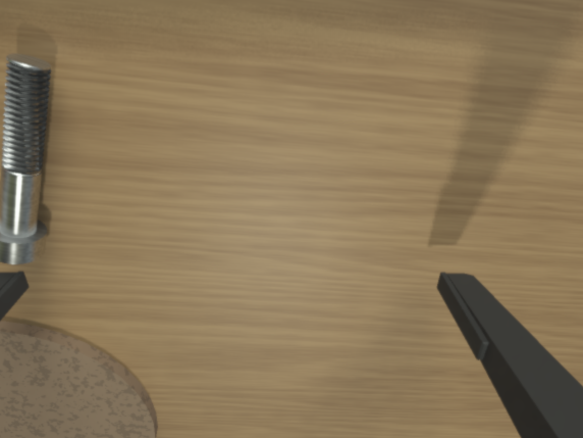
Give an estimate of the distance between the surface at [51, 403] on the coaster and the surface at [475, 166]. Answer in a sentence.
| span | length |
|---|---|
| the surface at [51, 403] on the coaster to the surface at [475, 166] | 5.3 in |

A string stretched from the surface at [51, 403] on the coaster to the surface at [475, 166] would measure 5.3 in.

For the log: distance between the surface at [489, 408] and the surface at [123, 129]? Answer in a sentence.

The 3D distance between the surface at [489, 408] and the surface at [123, 129] comes to 5.6 in.

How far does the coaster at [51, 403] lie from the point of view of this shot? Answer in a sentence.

Along the camera's viewing axis, the coaster at [51, 403] is 4.7 in out.

